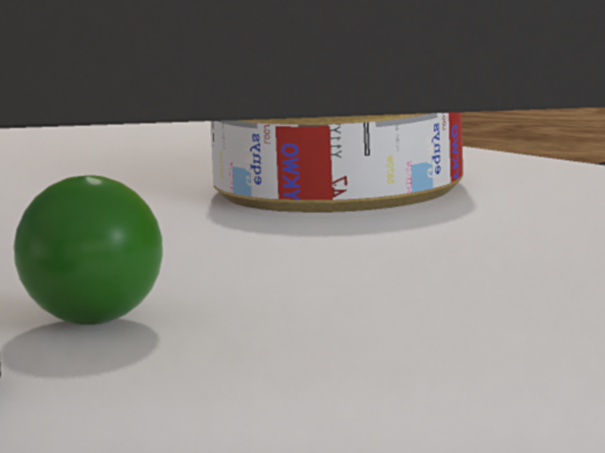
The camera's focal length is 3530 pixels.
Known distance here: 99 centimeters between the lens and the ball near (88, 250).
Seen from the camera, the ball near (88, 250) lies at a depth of 99 centimeters.
